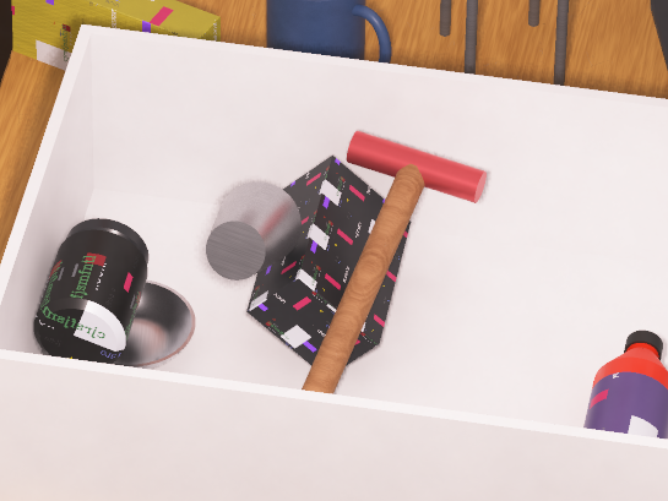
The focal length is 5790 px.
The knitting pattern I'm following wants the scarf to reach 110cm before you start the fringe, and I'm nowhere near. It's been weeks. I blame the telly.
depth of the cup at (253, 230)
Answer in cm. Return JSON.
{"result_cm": 449}
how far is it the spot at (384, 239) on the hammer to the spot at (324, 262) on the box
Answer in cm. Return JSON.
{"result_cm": 5}
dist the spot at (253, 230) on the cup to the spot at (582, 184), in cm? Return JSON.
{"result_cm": 33}
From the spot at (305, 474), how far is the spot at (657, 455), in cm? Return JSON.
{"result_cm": 28}
